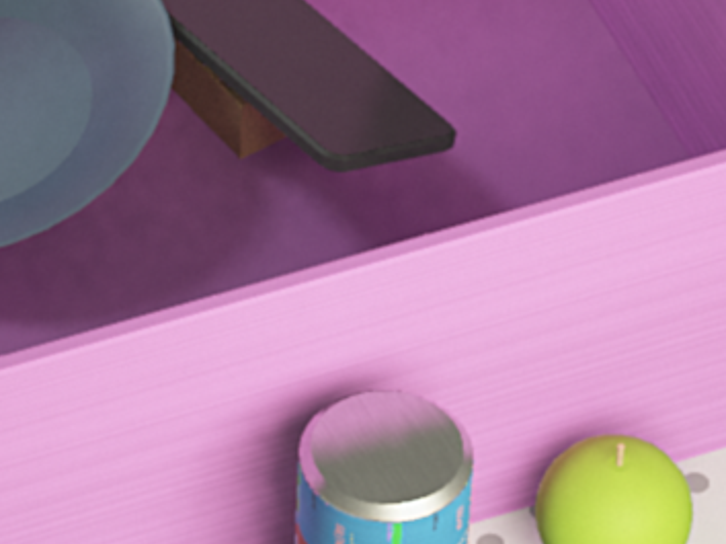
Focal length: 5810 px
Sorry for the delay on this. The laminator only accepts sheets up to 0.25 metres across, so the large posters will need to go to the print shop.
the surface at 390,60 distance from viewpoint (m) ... 2.5
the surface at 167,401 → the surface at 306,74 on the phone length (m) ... 0.27
